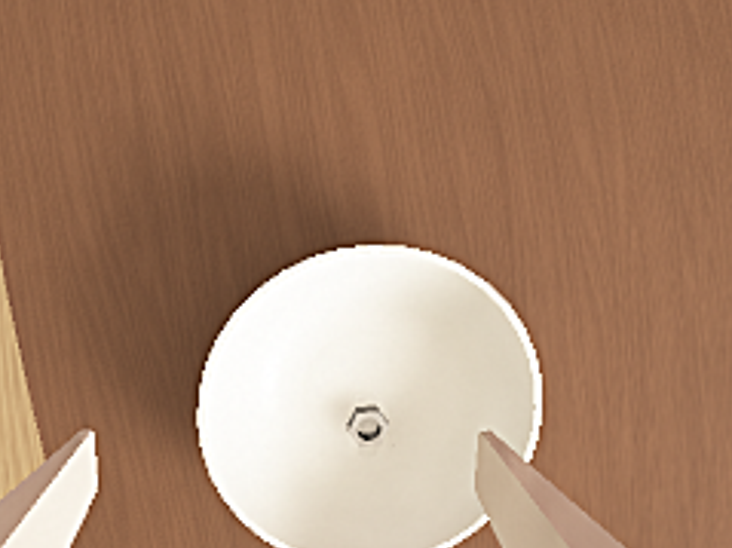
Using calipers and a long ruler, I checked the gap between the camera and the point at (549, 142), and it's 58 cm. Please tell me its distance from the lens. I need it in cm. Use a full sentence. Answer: In camera coordinates, the point at (549, 142) has a depth of 58 cm.
